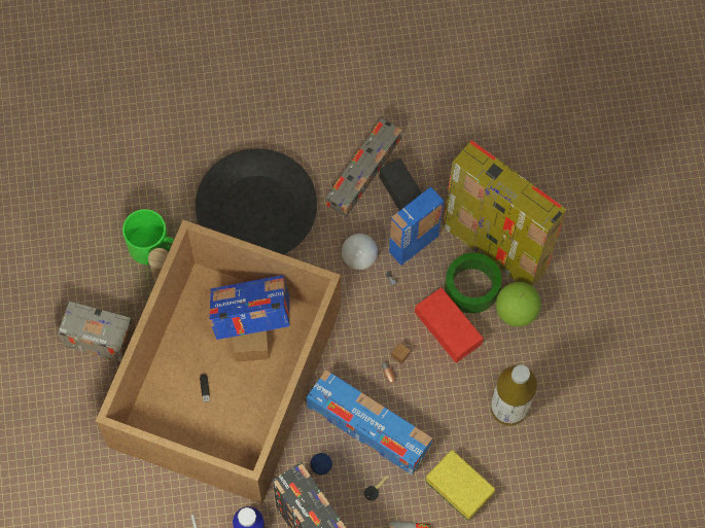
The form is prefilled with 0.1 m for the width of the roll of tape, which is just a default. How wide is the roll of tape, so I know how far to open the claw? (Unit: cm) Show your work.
Depth ~ 306.5 cm
Edge pixels: (445, 283), (500, 283)
Size in the image = 500 - 445 = 55 px
Focal length ~ 1670 px
Physical size = depth * size in the image / focal length = 306.5 * 55 / 1670 = 10.1 cm
